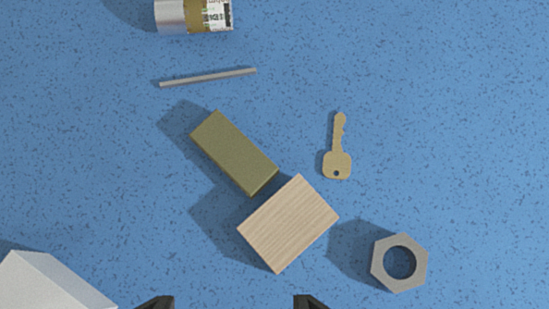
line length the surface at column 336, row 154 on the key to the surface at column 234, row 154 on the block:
6.7 cm.
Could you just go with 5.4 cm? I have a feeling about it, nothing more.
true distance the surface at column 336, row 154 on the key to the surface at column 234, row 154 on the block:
6.7 cm.
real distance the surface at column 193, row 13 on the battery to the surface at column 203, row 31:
1.6 cm.
